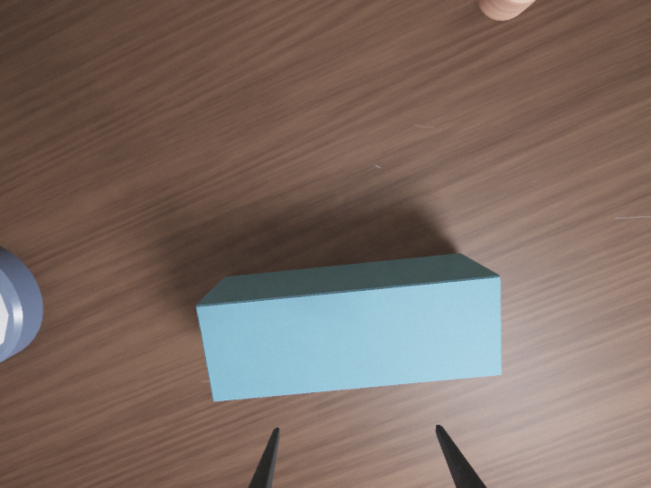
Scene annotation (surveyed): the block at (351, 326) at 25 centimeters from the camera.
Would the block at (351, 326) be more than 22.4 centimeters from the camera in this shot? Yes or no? yes
